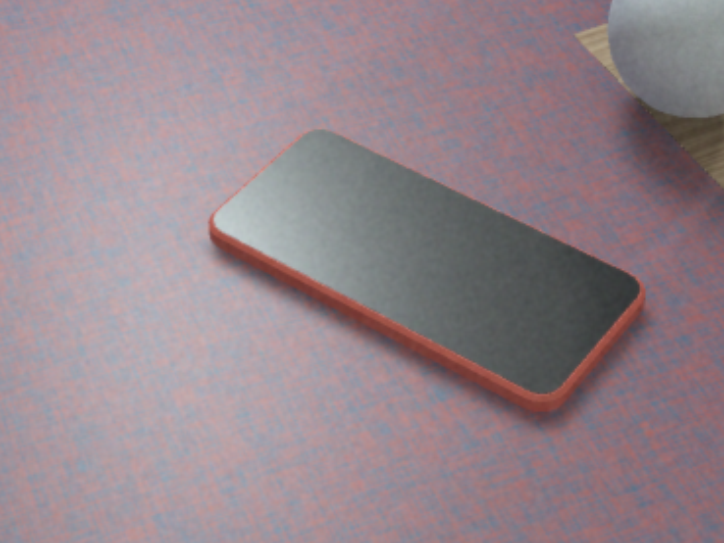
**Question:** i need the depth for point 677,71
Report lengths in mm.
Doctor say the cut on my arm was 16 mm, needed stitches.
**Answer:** 691 mm.

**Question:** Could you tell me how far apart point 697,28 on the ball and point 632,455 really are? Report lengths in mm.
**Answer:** 166 mm.

